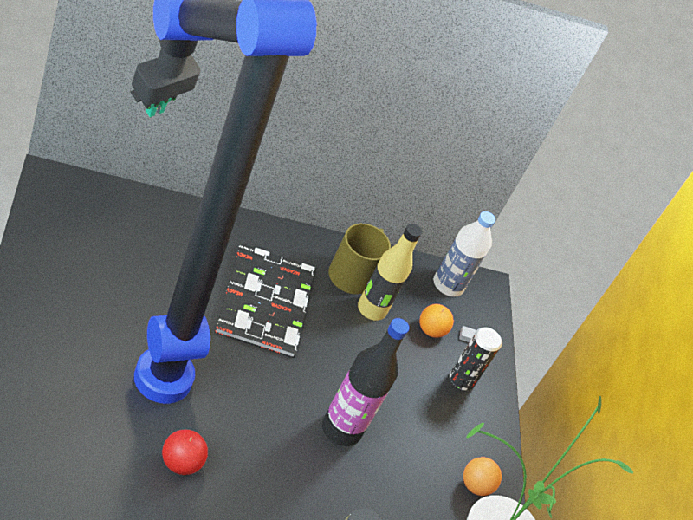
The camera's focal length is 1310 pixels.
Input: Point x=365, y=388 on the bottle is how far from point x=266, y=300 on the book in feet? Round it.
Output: Approximately 1 foot.
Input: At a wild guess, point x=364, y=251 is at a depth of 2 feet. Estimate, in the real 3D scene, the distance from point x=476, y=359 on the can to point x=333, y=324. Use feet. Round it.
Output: Somewhere around 1 foot.
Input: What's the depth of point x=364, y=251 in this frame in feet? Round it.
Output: I'd say 8 feet.
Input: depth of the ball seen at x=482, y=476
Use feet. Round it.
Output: It's roughly 7 feet from the lens.
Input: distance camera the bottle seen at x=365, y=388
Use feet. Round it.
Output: 7 feet.
